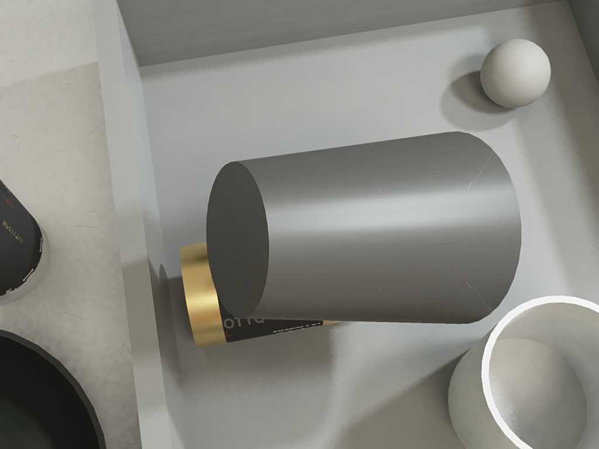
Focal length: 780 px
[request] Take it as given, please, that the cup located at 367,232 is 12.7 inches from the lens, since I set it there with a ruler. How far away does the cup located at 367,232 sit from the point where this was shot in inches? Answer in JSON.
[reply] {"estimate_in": 12.7}
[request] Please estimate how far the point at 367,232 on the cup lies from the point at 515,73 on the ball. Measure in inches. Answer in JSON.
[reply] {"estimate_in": 8.4}
